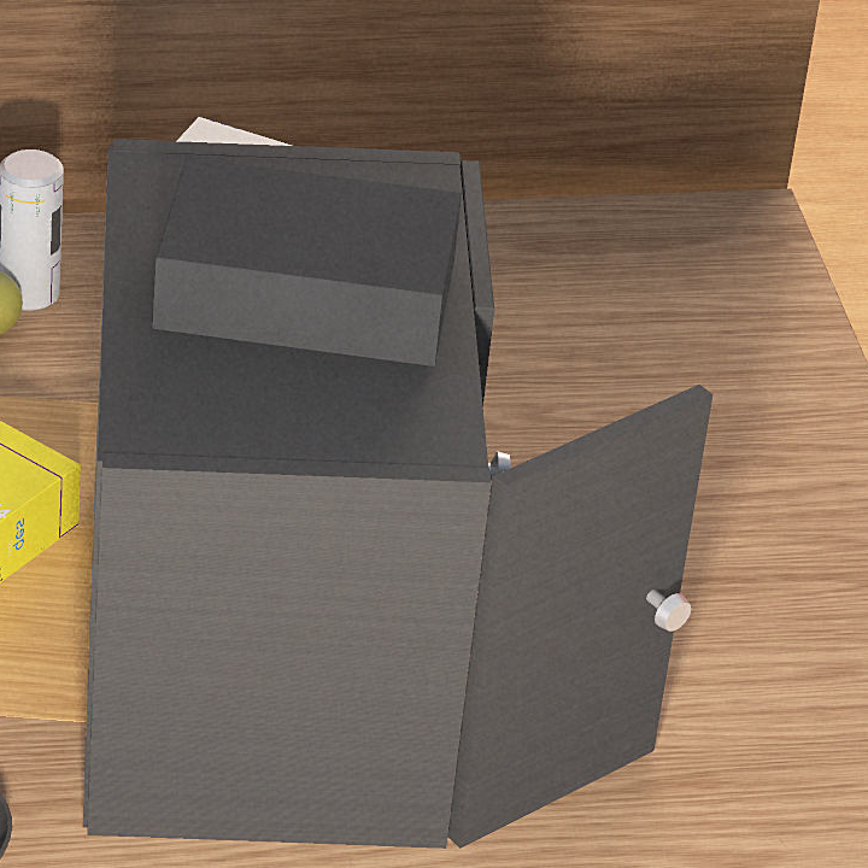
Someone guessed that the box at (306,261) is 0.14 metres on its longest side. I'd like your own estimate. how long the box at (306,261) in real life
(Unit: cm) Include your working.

Distance from the camera ≈ 259.7 cm
Edge pixels: (162, 241), (450, 279)
Apparent size = √((450 − 162)² + (279 − 241)²) = 290 px
Focal length ≈ 3800 px
Actual size = distance from the camera × apparent size / focal length = 259.7 × 290 / 3800 = 19.8 cm
